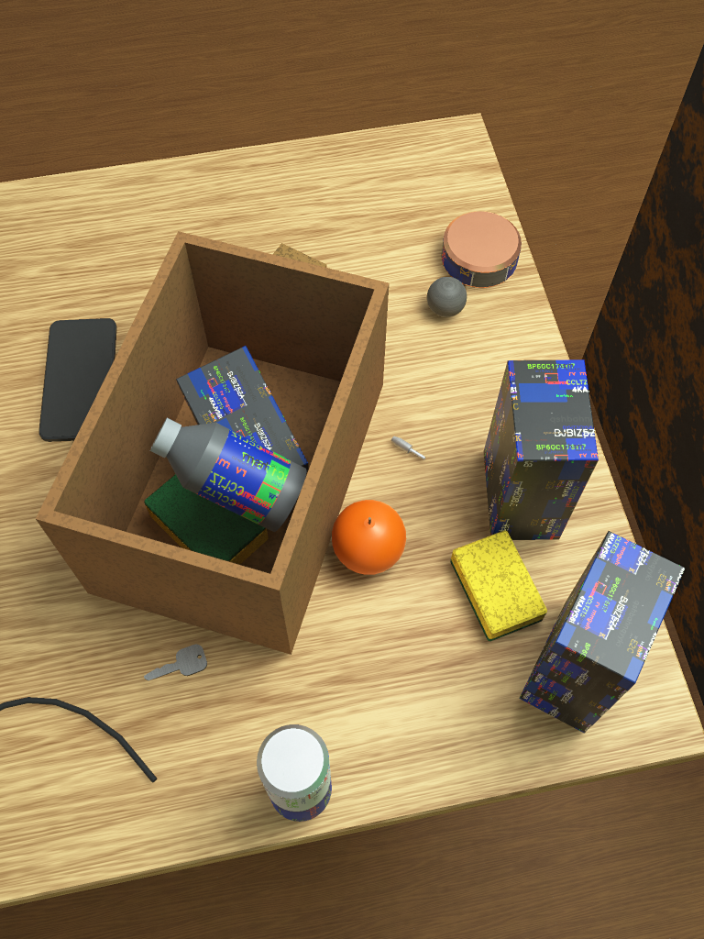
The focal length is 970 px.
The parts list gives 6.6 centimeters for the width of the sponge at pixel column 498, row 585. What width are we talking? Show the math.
Actual span = 6.6 cm (given)
There's nothing to calculate: the width is 6.6 cm.
